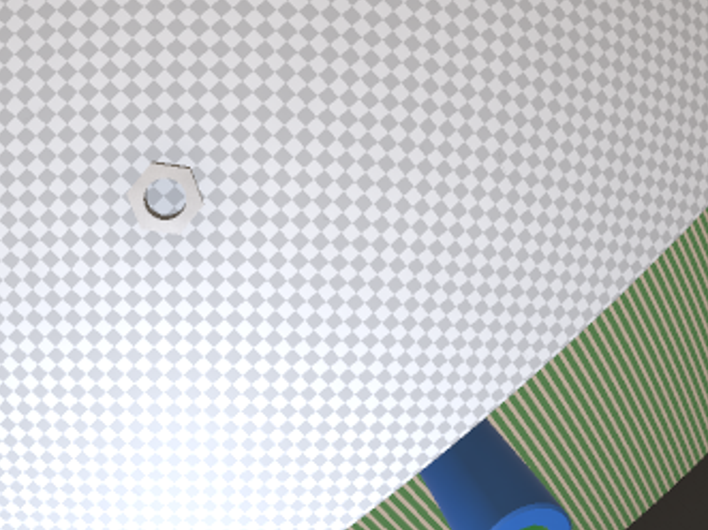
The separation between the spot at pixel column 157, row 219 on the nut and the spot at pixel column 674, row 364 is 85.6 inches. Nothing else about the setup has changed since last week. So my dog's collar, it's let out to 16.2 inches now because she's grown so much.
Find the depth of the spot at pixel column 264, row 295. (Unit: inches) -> Depth: 21.5 inches.
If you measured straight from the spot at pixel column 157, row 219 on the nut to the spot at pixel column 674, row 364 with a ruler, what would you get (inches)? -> 85.6 inches, as you mentioned.
